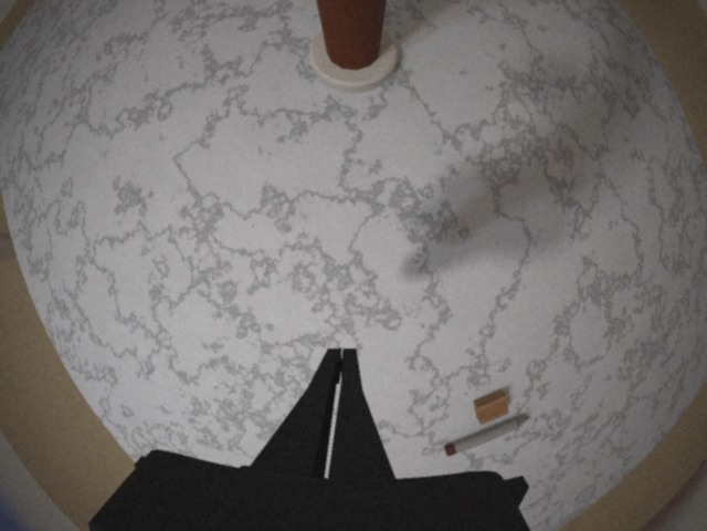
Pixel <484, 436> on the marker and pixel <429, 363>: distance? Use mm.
134 mm.

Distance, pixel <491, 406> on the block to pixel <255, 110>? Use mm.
422 mm.

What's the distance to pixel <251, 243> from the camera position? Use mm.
292 mm.

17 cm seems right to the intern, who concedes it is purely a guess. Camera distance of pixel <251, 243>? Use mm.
292 mm.

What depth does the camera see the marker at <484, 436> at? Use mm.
306 mm.

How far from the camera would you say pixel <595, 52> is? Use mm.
251 mm.

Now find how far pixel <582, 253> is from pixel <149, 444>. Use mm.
671 mm.

